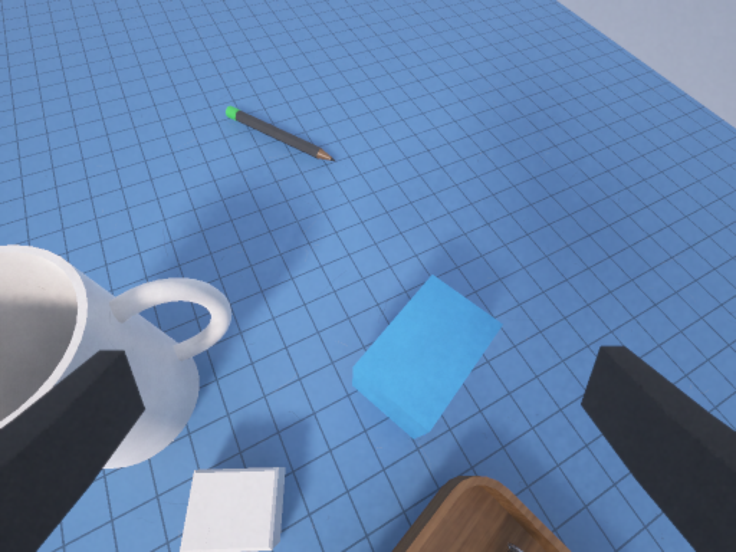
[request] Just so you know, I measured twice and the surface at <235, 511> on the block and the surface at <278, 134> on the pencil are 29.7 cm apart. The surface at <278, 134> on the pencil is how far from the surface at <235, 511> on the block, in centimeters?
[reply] 29.7cm
